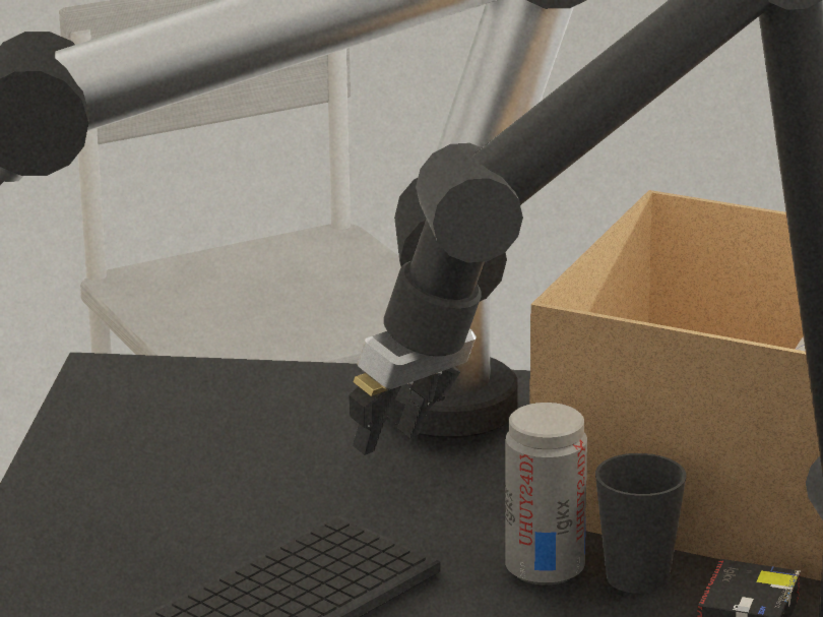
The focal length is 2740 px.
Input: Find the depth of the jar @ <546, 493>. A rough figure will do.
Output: The distance from the camera to the jar @ <546, 493> is 2.4 m.
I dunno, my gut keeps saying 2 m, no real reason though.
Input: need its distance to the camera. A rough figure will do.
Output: The jar @ <546, 493> is at a depth of 2.4 m.
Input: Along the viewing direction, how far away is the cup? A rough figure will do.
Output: Measured from the camera, the cup is 2.4 m away.
